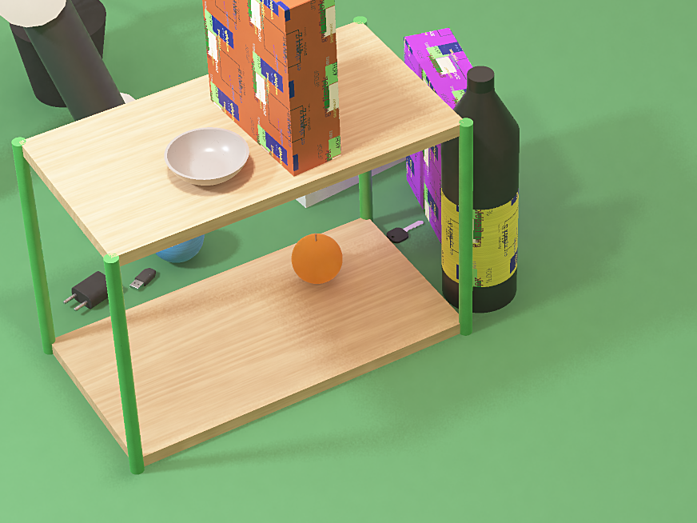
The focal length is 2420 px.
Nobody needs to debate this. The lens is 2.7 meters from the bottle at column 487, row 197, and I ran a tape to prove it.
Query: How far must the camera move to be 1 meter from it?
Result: Going by the figure you gave, it's 1.7 meters.
